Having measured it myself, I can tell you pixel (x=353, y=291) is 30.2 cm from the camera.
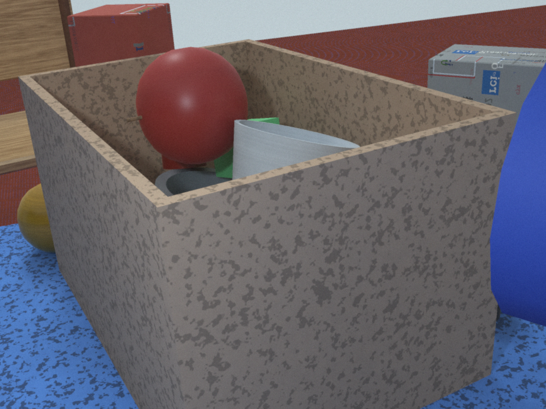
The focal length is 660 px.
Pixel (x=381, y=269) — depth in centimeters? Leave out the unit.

30.6

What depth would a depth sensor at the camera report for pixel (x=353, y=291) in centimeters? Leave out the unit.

30.2

